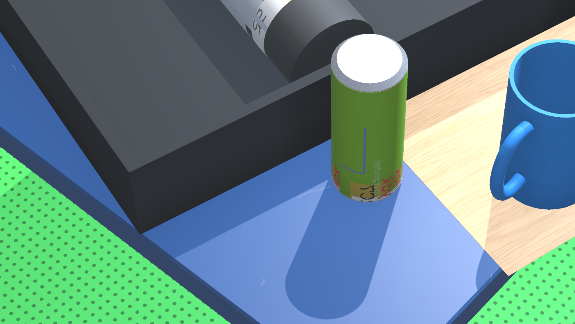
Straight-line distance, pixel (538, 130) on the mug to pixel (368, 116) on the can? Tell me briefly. ~4.7 inches
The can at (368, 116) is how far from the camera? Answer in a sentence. I'd say 42.1 inches.
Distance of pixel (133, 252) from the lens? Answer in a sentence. It's 81.5 inches away.
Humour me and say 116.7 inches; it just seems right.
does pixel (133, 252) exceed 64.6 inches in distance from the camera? yes
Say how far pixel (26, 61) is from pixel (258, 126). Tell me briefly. About 8.6 inches.
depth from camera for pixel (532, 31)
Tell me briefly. Somewhere near 48.9 inches.
